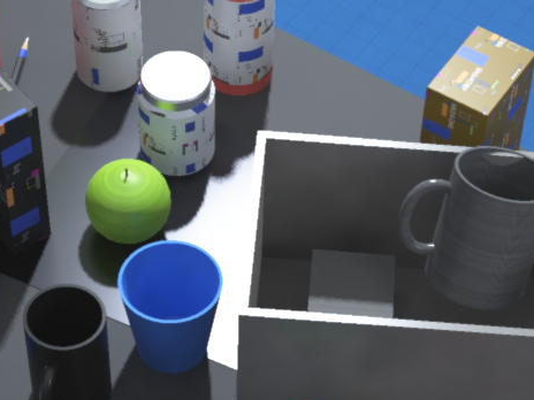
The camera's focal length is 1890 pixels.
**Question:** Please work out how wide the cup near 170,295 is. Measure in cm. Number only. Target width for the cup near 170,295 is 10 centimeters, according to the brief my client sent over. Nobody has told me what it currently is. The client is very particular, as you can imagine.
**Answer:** 9

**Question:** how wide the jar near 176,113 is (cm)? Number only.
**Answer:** 7

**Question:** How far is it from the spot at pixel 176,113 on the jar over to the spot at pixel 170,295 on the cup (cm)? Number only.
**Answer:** 18

